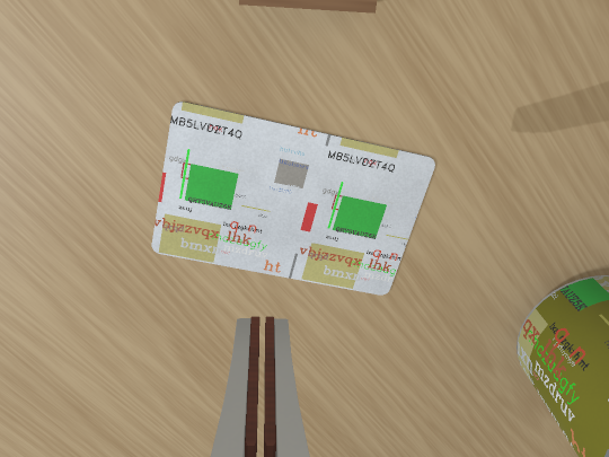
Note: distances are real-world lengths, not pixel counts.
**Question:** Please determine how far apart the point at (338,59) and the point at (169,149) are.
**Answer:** Close to 6 cm.

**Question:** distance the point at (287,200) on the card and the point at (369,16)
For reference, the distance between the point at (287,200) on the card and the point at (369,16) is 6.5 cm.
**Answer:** The stated value is 6.5 cm.

